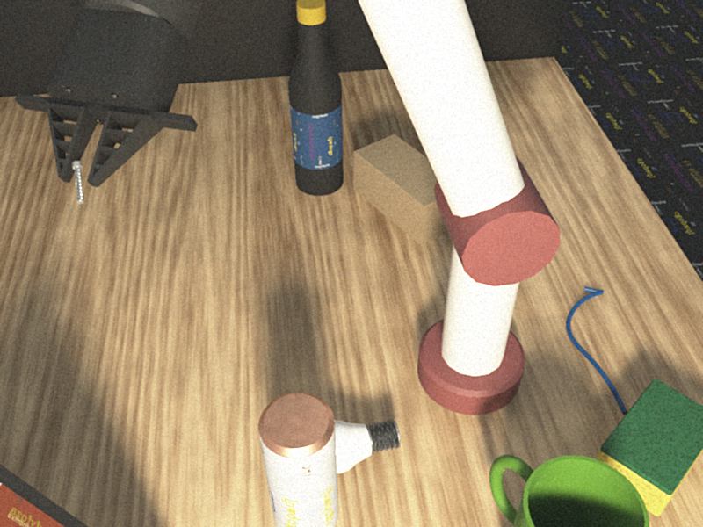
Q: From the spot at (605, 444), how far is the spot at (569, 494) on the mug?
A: about 7.4 centimeters
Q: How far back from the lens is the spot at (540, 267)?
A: about 55.4 centimeters
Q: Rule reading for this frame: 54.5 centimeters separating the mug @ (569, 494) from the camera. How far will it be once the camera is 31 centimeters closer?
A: 23.5 centimeters
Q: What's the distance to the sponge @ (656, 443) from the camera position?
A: about 60 centimeters
